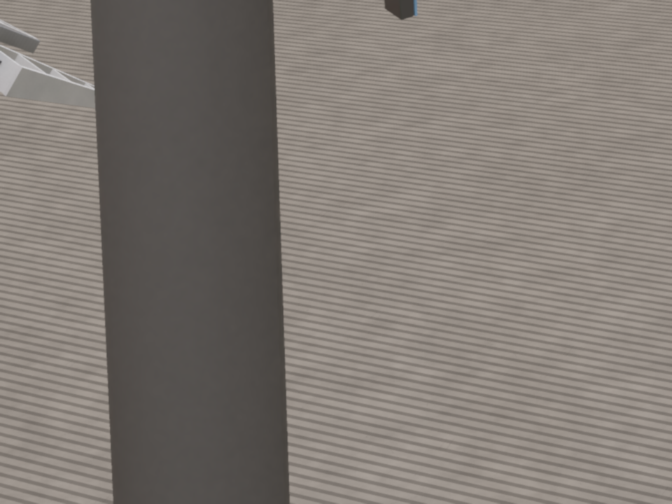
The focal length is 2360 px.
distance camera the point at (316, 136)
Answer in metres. 4.27
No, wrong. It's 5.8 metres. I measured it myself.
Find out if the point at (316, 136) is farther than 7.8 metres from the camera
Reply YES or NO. NO
